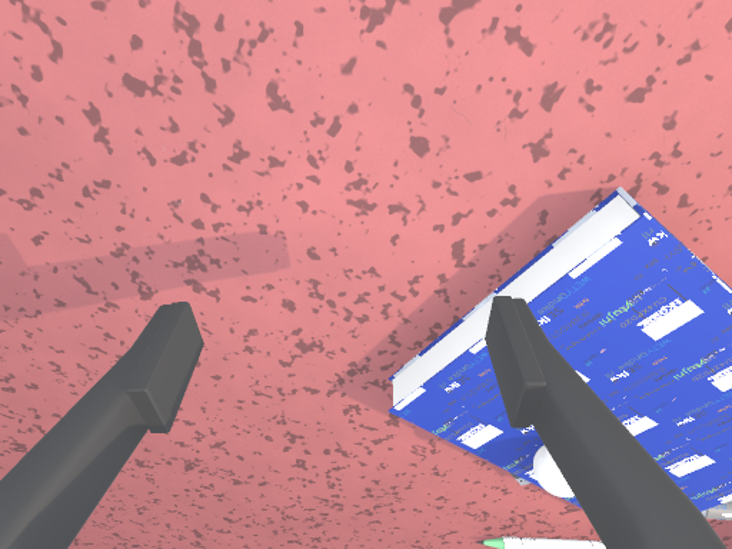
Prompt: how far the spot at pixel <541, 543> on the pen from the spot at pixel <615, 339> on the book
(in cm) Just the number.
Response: 26

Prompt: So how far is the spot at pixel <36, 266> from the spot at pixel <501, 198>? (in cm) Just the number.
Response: 22

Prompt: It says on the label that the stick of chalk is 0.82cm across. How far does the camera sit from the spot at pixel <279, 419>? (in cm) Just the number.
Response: 28

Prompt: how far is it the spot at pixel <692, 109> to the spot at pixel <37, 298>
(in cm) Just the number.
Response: 31

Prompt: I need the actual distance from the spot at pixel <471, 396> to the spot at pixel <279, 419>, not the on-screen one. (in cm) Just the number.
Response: 13

